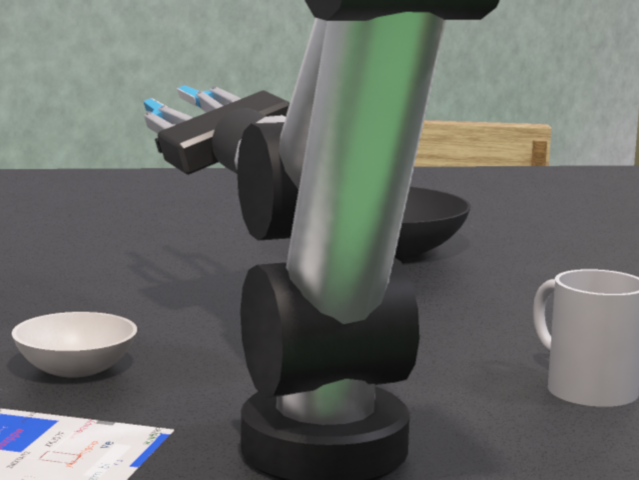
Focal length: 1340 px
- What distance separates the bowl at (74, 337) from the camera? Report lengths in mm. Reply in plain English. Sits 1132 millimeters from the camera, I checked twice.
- Using the given value, 1132 millimeters.
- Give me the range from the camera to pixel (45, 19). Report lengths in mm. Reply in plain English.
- 4048 millimeters.
